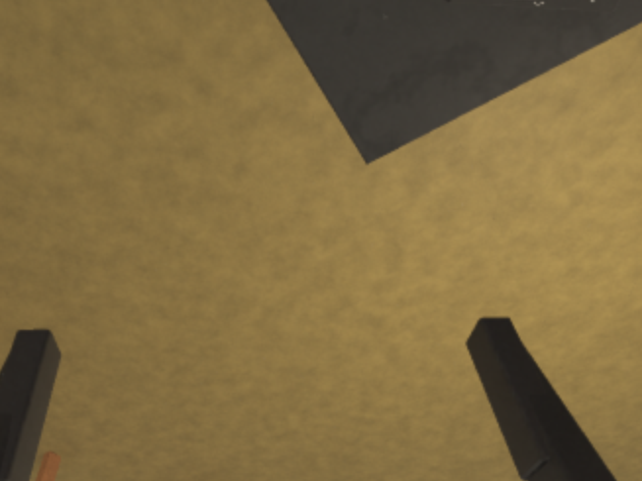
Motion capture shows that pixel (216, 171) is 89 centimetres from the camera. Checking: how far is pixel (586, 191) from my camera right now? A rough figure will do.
The z-distance from the camera to pixel (586, 191) is 102 centimetres.
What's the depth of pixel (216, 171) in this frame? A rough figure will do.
The range from the camera to pixel (216, 171) is 89 centimetres.
